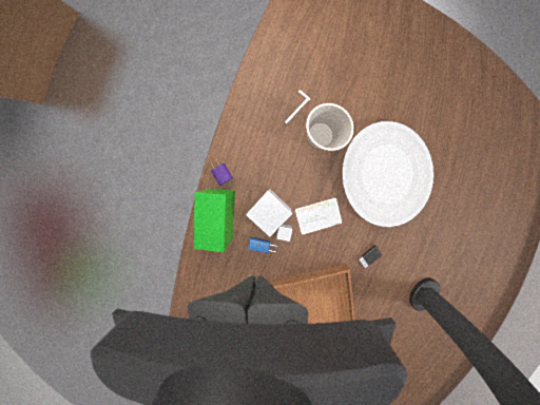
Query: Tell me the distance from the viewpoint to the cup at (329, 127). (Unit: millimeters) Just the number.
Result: 439
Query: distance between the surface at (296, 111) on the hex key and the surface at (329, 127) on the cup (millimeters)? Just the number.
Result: 72
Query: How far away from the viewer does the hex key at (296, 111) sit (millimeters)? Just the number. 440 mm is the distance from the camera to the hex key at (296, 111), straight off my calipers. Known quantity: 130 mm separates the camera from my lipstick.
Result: 440
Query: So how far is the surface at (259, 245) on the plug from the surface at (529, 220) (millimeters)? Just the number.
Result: 901
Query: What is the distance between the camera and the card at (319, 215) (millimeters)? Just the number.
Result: 472
